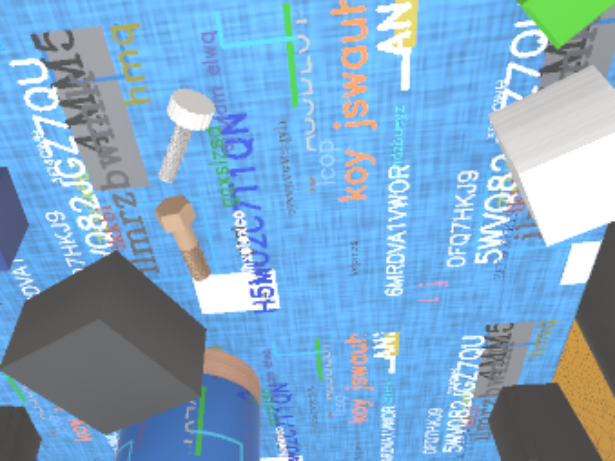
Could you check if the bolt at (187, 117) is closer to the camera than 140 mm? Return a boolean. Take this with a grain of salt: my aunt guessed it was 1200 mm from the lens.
false
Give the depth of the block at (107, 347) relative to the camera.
224 mm
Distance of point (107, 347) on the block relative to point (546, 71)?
181 mm
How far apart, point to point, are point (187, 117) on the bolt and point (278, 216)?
61 mm
